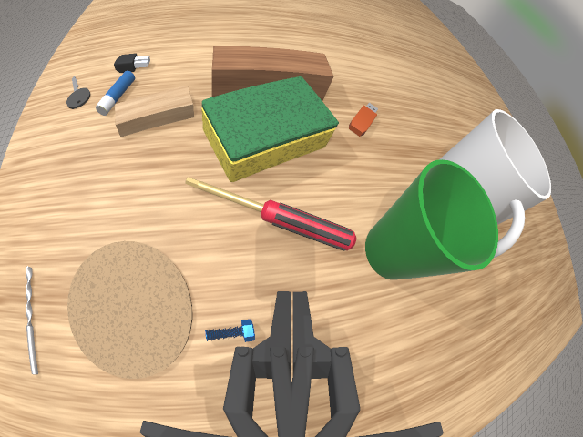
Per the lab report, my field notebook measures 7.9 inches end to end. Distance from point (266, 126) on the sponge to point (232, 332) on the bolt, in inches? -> 5.5
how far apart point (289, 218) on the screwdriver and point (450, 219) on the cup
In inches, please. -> 4.7
